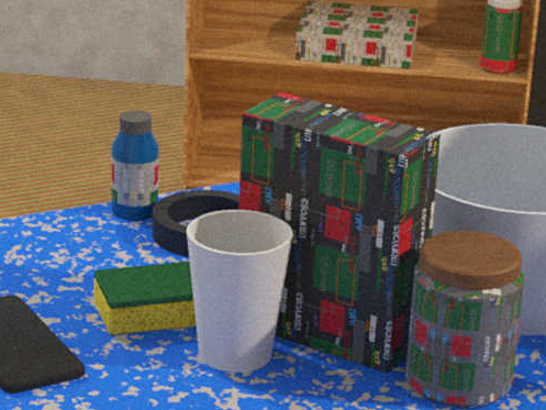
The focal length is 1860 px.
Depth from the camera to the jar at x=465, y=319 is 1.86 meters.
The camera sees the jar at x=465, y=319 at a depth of 1.86 meters.
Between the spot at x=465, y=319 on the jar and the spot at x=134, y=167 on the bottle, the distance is 0.56 meters.
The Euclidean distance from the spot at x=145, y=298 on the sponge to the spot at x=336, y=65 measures 2.37 meters.
